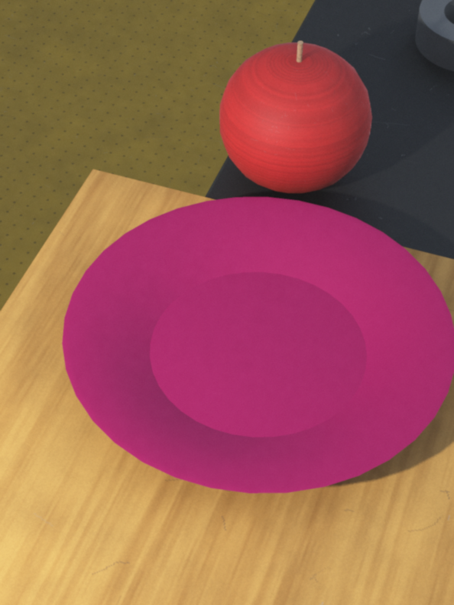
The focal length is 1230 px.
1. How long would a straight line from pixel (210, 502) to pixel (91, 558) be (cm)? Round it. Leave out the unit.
5
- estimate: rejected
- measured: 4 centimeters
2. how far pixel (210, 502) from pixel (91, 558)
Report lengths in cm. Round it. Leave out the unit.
4
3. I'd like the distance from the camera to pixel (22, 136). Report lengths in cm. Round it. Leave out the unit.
129
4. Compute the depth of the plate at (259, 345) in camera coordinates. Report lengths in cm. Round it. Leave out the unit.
41
